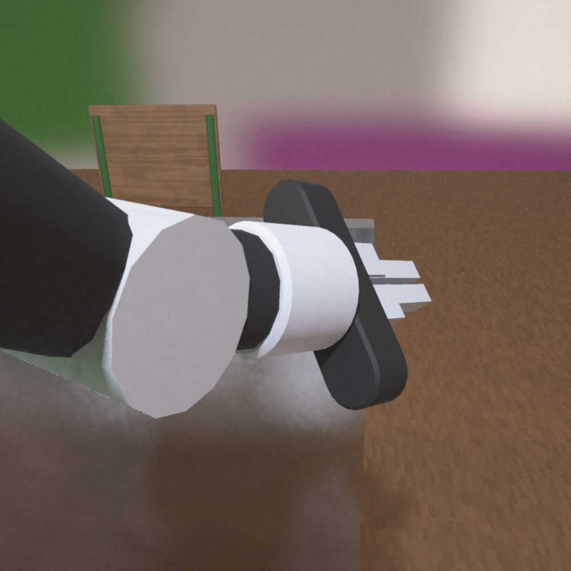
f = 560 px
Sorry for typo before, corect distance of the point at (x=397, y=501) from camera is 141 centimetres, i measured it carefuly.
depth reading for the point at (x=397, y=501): 141 centimetres.
